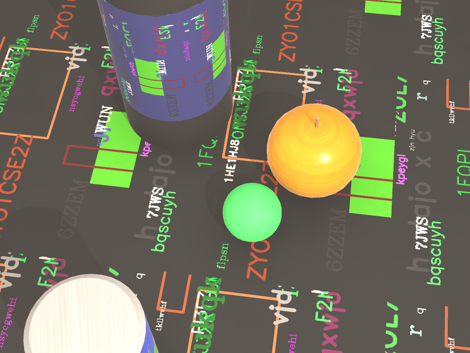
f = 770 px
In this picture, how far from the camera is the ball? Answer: 21.1 inches
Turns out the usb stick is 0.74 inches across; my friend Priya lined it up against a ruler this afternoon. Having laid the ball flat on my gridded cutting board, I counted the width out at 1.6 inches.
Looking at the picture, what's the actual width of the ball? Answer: 1.6 inches
